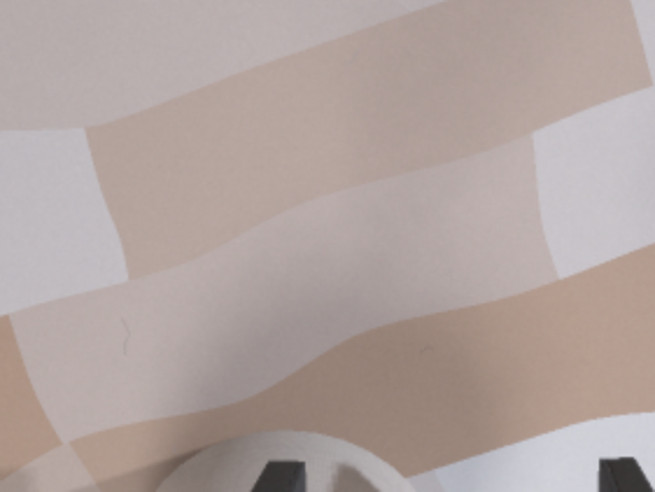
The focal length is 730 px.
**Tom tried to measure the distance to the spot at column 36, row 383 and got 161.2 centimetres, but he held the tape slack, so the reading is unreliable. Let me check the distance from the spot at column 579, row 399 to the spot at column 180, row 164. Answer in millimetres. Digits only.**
135

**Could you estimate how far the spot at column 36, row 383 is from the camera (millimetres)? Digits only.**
236

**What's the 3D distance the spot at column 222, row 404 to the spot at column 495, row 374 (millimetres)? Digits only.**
82

